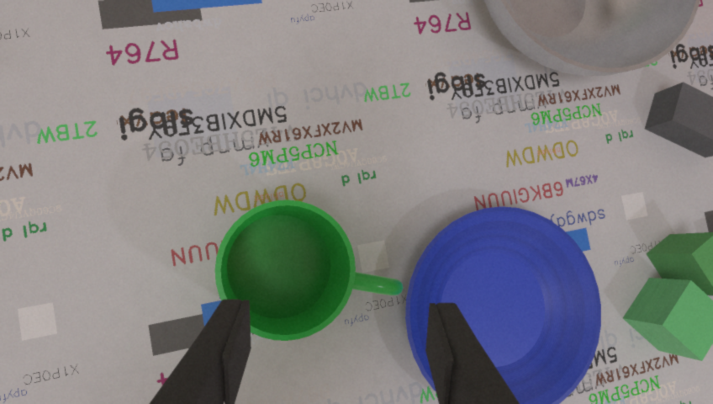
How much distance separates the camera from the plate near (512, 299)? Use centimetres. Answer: 37.8 centimetres from the camera.
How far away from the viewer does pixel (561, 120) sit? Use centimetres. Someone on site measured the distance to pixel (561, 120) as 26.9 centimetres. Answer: The depth is 26.9 centimetres.
